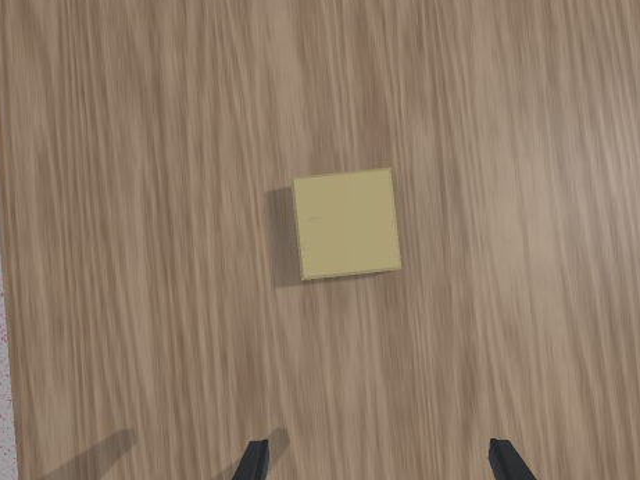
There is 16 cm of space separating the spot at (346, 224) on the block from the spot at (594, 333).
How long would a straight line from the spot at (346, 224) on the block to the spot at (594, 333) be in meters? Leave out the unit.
0.16
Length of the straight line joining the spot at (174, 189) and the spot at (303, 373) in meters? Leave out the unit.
0.129
